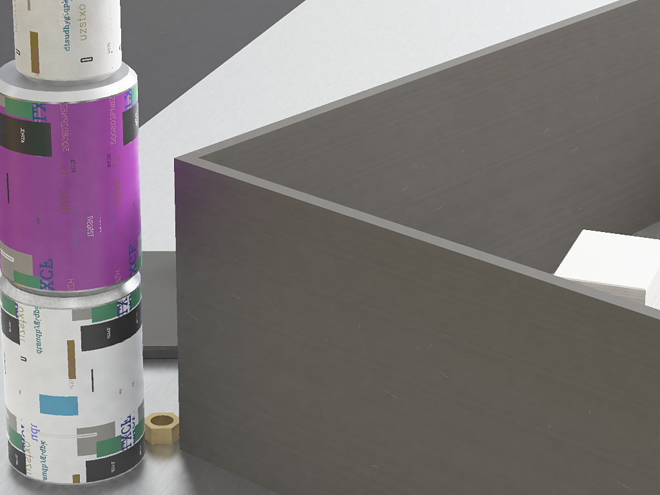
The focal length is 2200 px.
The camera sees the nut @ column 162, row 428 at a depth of 47 inches.
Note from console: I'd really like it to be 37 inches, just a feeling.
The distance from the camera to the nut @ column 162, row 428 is 47 inches.
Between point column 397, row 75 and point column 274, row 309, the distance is 29 inches.
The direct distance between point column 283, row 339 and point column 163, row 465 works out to 5 inches.
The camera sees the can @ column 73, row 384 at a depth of 45 inches.
